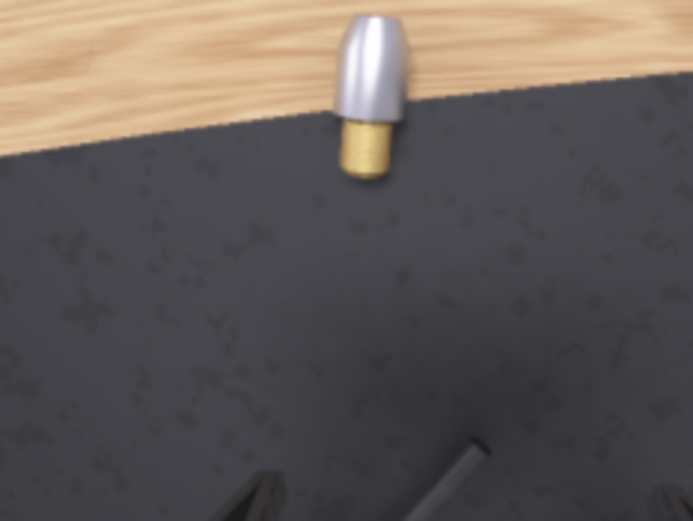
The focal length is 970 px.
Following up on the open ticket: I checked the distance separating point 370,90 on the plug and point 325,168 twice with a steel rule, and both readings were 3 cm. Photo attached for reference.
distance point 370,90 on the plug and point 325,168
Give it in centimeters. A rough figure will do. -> 3 cm
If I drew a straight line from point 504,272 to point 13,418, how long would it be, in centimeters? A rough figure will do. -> 14 cm
